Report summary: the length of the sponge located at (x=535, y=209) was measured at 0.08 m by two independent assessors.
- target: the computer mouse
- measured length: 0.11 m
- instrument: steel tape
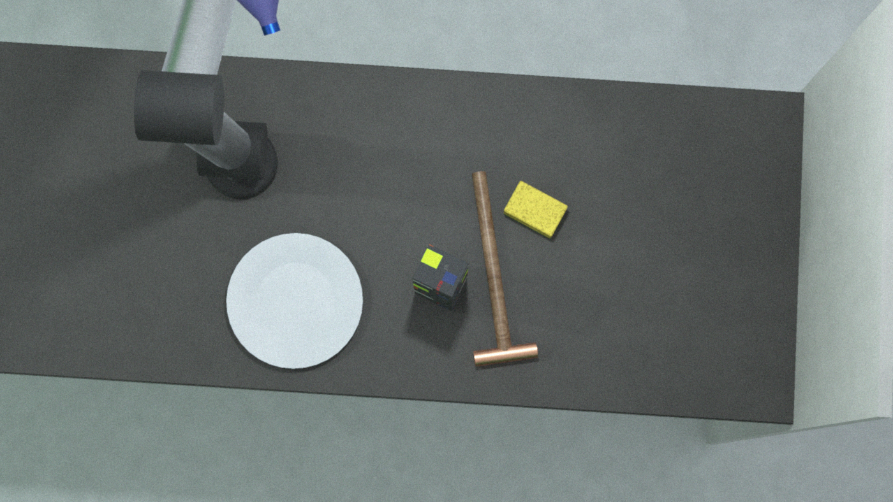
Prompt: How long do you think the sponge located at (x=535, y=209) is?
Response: 0.08 m

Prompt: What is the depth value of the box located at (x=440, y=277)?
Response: 2.2 m

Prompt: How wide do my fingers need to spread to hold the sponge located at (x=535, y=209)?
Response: 0.06 m

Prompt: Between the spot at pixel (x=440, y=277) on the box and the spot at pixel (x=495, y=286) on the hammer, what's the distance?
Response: 0.17 m

